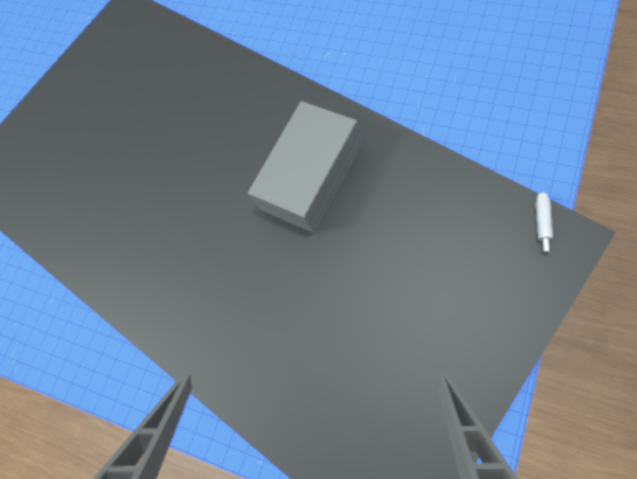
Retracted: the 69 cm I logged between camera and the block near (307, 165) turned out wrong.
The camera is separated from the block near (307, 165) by 39.6 cm.
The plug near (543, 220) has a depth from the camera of 36.3 cm.
